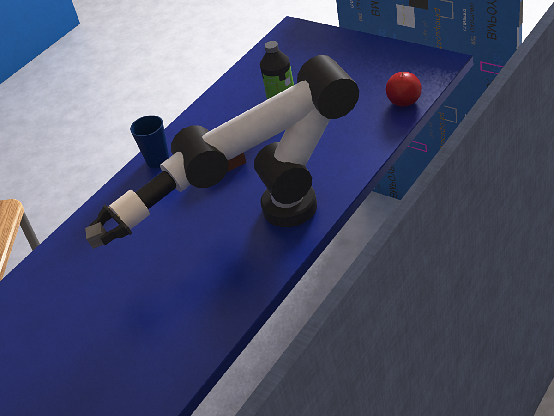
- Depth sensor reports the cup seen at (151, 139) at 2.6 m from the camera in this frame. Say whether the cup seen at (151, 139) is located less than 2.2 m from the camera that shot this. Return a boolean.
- False
